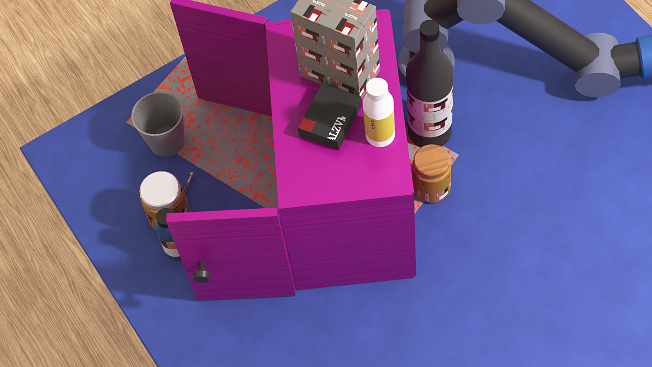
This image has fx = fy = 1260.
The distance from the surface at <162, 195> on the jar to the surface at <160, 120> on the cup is 0.2 m.
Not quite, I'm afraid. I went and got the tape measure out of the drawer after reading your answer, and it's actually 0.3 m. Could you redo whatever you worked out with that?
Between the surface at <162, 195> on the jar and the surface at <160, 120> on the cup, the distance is 0.3 m.
